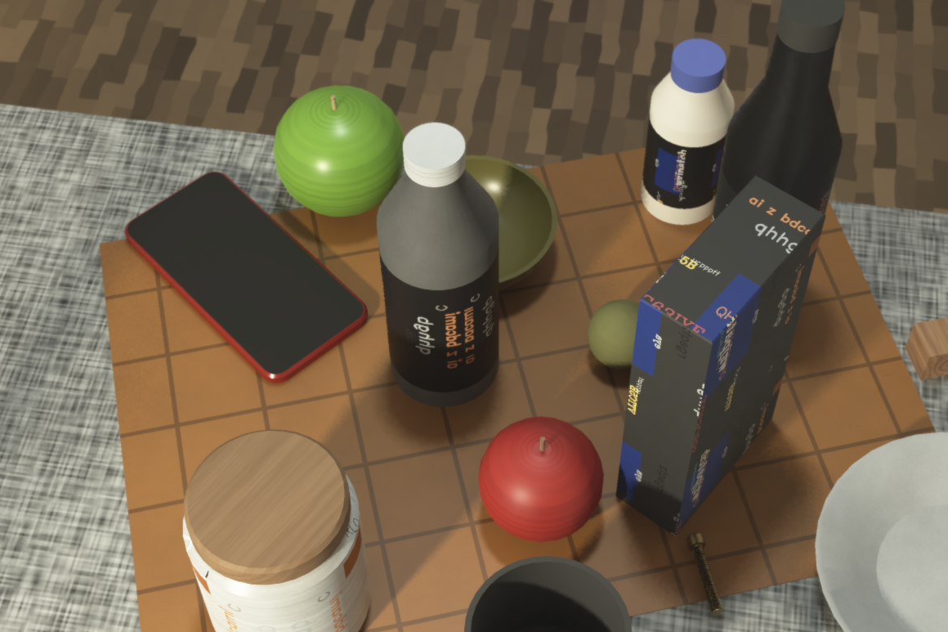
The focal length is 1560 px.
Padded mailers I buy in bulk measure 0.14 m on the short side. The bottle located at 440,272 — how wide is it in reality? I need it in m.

approx. 0.06 m

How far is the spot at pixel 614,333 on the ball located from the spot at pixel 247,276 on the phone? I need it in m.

approx. 0.223 m

